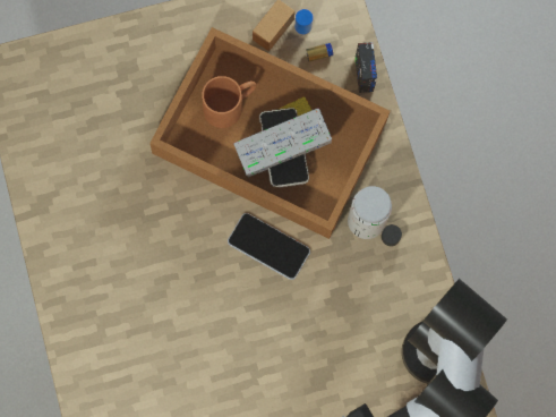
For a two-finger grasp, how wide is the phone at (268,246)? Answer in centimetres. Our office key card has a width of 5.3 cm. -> Approx. 7 cm.
